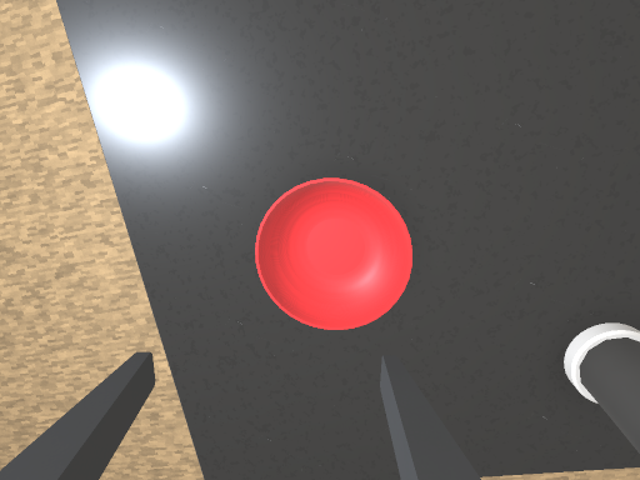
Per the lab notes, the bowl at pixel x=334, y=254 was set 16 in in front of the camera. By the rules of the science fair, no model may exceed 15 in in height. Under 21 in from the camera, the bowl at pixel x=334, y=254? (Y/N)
Y
